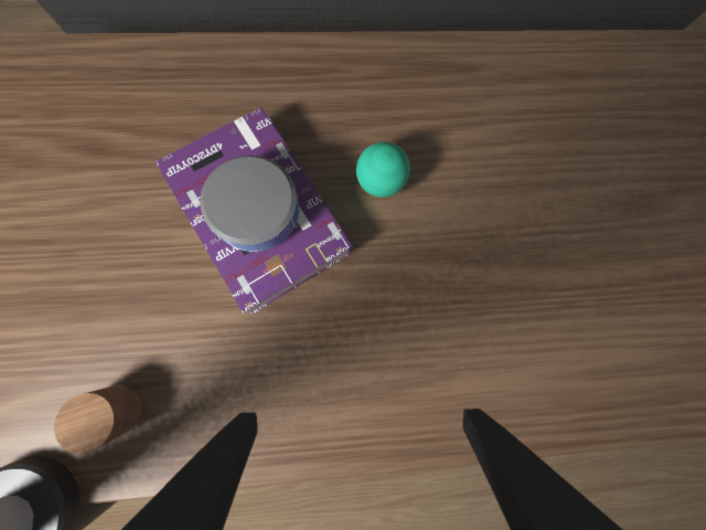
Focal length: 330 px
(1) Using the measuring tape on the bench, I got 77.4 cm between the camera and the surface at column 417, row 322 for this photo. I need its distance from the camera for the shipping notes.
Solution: It's 77.4 cm, as stated.
